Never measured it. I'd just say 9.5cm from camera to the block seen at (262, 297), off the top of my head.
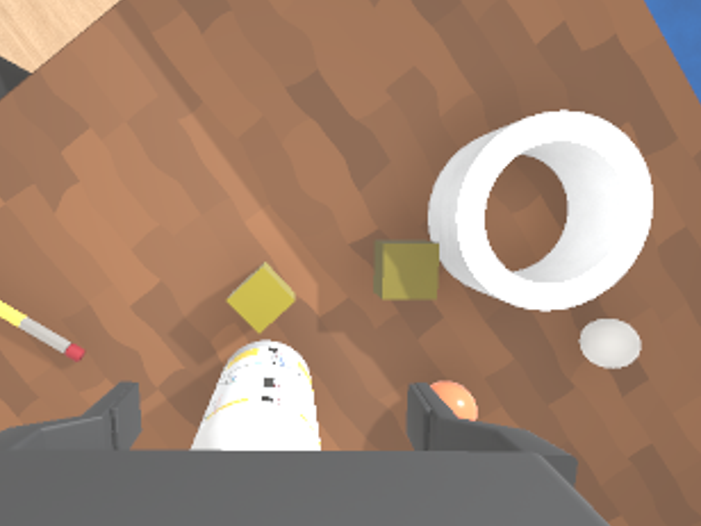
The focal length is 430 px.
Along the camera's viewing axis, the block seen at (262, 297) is 25.2cm out.
